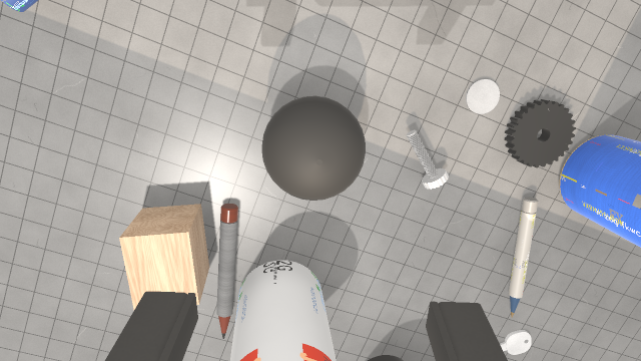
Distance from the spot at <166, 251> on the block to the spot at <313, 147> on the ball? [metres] Approx. 0.115 metres.
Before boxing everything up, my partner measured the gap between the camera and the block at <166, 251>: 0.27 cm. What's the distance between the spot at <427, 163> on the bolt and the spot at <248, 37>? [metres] Approx. 0.152 metres.
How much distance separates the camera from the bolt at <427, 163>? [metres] Approx. 0.308 metres.
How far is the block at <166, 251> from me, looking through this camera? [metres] Roughly 0.267 metres. The 0.27 cm figure must have the wrong number or unit.
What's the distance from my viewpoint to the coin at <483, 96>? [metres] Approx. 0.309 metres.
